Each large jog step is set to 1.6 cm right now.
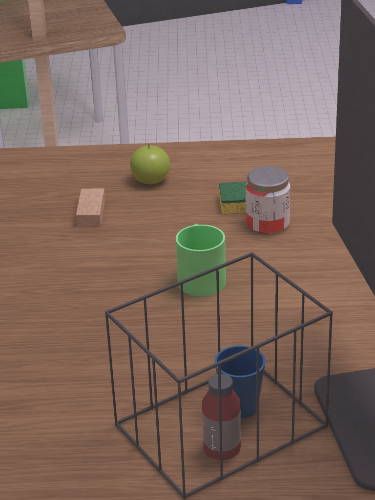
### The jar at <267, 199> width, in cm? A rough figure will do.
For the jar at <267, 199>, the width is 7 cm.

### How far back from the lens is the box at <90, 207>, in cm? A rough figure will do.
The scene depth at the box at <90, 207> is 195 cm.

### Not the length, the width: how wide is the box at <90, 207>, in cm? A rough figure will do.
The width of the box at <90, 207> is 4 cm.

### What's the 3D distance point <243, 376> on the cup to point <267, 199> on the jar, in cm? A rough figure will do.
The distance from point <243, 376> on the cup to point <267, 199> on the jar is 46 cm.

